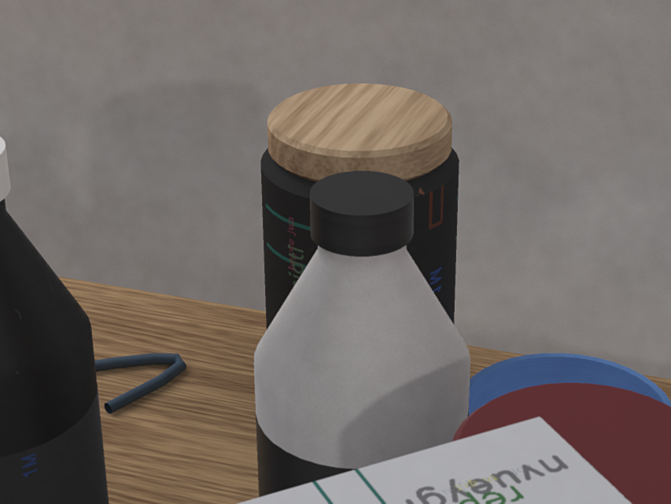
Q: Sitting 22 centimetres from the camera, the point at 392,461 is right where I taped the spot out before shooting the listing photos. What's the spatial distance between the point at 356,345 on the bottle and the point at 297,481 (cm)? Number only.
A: 4
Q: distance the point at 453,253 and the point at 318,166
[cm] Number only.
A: 6.4
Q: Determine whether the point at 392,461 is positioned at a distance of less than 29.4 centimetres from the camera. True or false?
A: true
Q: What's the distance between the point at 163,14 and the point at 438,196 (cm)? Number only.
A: 30
